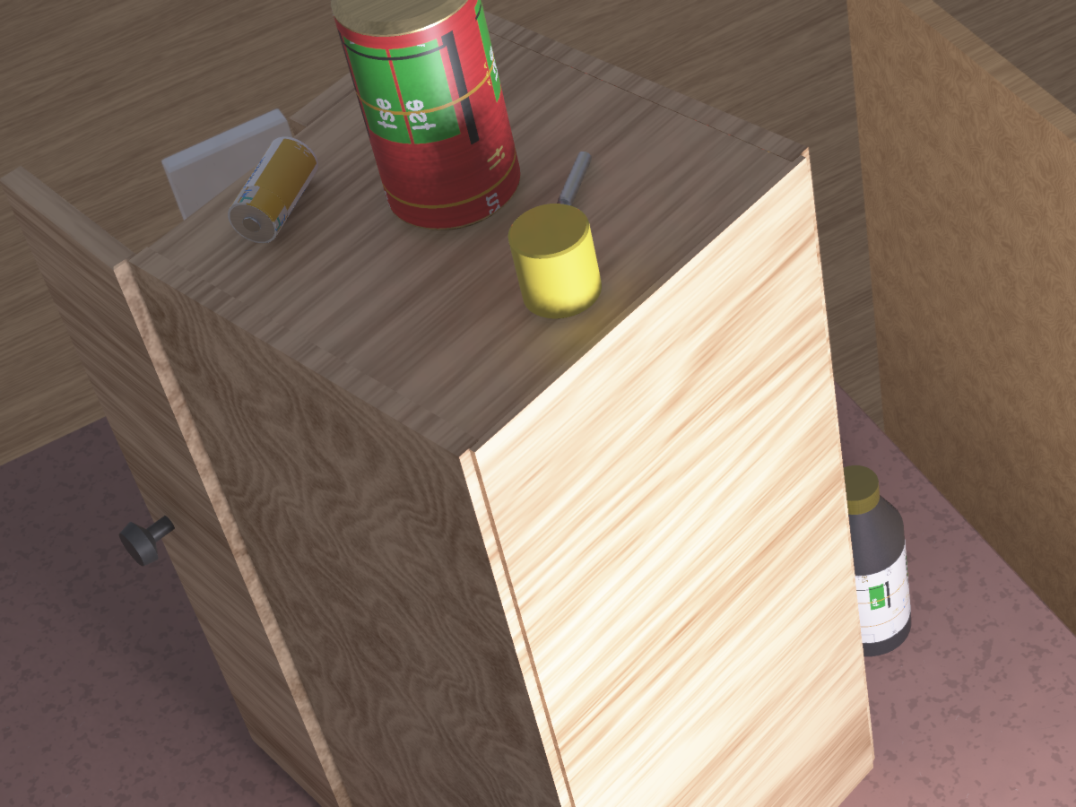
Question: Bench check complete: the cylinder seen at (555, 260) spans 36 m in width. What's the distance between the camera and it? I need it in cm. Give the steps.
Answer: 36 m can't be right, so I'll go by the picture.
Physical span ≈ 3.6 cm
Opposite edges: (515, 270), (595, 251)
Span in pixels = √((595 − 515)² + (270 − 251)²) = 82 px
Focal length ≈ 2170 px
Distance from the camera = focal length × physical span / span in pixels = 2170 × 3.6 / 82 = 95.3 cm
